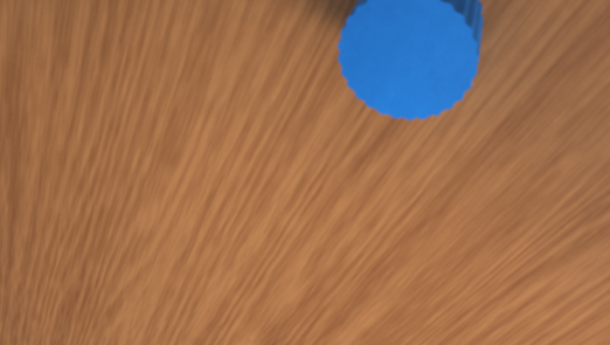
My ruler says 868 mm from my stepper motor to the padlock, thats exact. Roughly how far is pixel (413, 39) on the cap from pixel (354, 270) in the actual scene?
118 mm.
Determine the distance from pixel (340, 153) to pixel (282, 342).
123 mm.
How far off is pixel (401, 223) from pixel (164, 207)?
99 mm.
